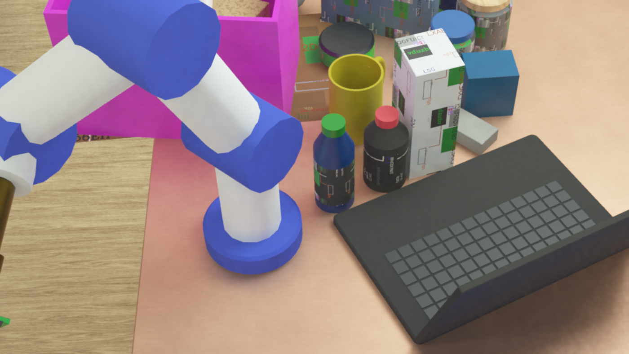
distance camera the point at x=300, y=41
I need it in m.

1.534 metres

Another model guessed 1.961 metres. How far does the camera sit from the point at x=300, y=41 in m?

1.534 metres

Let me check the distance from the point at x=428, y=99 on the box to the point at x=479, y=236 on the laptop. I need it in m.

0.187 metres

